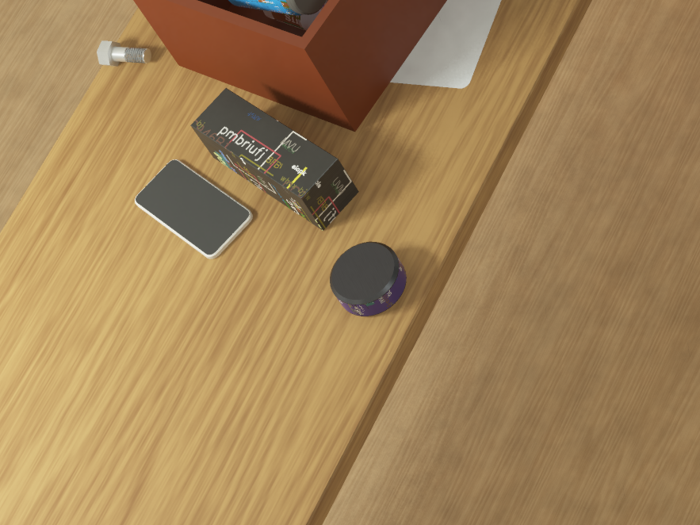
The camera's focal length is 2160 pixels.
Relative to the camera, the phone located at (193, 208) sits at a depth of 2.67 metres.
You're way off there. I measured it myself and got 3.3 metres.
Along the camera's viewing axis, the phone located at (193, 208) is 3.3 metres out.
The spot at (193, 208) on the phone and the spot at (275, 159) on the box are 0.19 metres apart.
